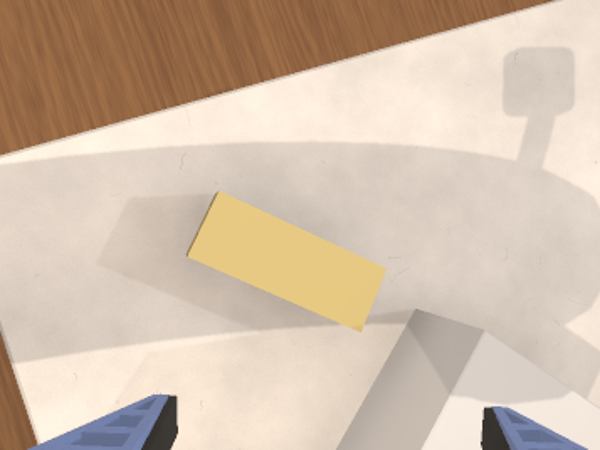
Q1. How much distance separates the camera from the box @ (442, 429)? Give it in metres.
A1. 0.285 m

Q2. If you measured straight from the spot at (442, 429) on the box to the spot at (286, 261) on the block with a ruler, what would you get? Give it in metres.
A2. 0.113 m

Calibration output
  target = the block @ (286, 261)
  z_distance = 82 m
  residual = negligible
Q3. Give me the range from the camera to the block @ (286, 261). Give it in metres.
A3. I think there's been a mix-up: it looks like 0.331 m, not 82 m.

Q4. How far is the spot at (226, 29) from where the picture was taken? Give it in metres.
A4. 1.052 m

